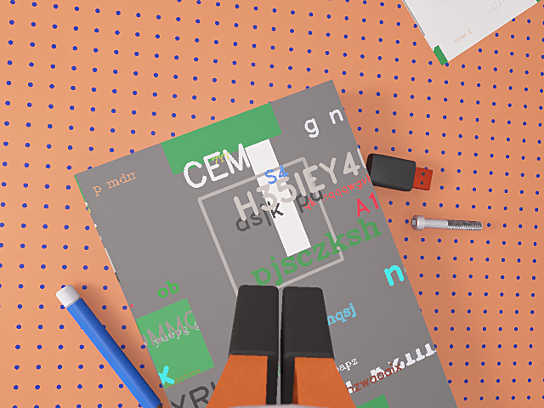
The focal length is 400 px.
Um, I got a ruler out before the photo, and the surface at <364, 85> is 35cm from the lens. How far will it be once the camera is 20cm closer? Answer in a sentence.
Going by the figure you gave, it's 15cm.

